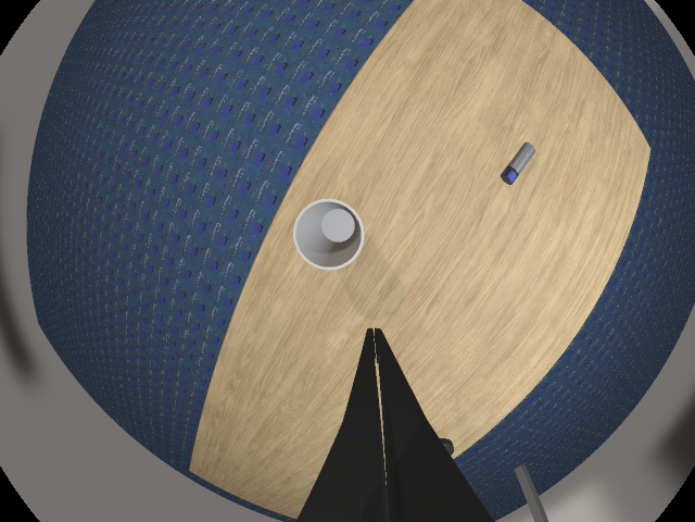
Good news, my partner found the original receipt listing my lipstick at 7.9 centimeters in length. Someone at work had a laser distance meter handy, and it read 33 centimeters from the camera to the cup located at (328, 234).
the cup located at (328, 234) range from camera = 33 centimeters
